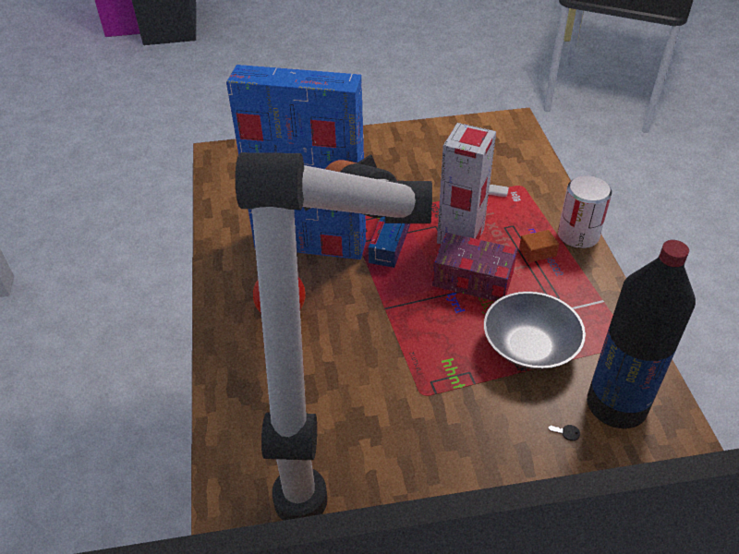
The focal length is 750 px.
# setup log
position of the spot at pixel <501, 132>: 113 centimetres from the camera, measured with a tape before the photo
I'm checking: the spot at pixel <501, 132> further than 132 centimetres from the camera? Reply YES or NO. NO
